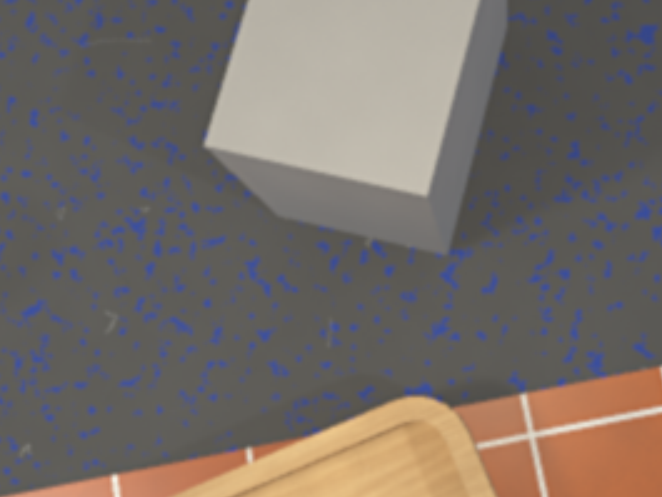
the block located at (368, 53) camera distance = 227 mm
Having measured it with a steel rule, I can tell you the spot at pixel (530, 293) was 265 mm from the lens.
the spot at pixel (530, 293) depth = 265 mm
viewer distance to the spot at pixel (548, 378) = 257 mm
